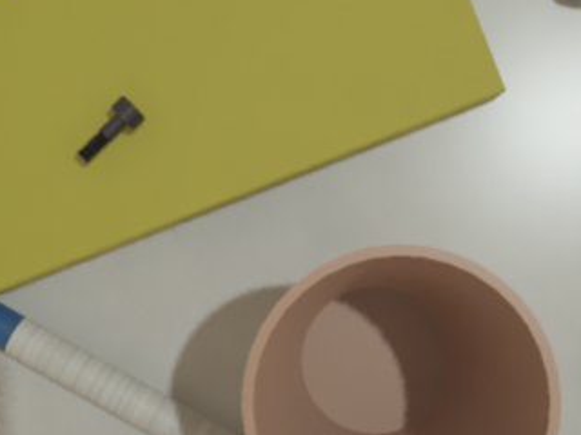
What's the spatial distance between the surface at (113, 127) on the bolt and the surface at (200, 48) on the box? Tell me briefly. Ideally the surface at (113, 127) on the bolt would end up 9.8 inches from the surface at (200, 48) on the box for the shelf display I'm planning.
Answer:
Roughly 1.6 inches in a straight line.
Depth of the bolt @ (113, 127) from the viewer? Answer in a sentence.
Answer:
It's 12.7 inches away.
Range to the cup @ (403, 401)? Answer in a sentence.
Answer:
It's 13.7 inches away.
